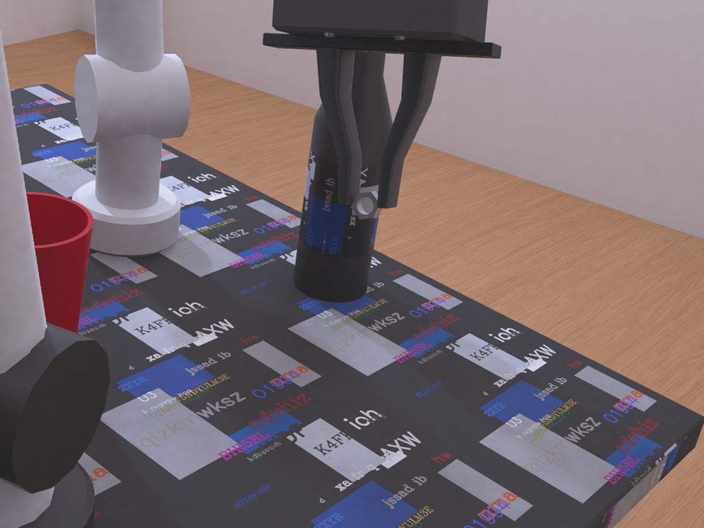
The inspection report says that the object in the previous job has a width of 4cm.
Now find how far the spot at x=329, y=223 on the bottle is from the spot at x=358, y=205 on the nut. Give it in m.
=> Roughly 0.281 m in a straight line.
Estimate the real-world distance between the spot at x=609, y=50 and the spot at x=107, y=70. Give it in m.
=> About 2.82 m apart.
